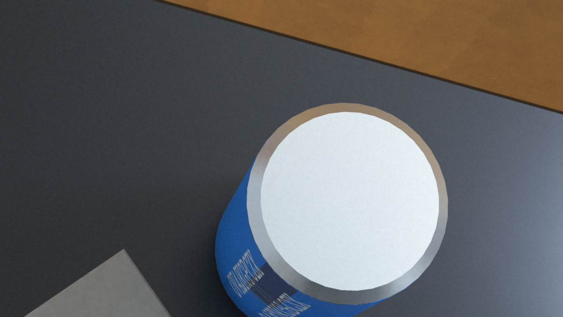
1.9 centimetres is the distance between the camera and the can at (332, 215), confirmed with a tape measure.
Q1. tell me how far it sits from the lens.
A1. I think there's been a mix-up: it looks like 45.6 centimetres, not 1.9 centimetres.

